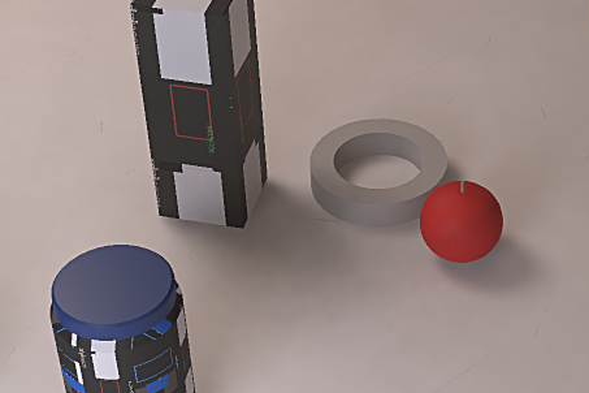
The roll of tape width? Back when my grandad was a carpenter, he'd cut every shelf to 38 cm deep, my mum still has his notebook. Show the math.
Depth ≈ 126.9 cm
Endpoints: (311, 172), (446, 172)
Size in the image = 446 - 311 = 135 px
Focal length ≈ 1530 px
Physical size = depth * size in the image / focal length = 126.9 * 135 / 1530 = 11.2 cm
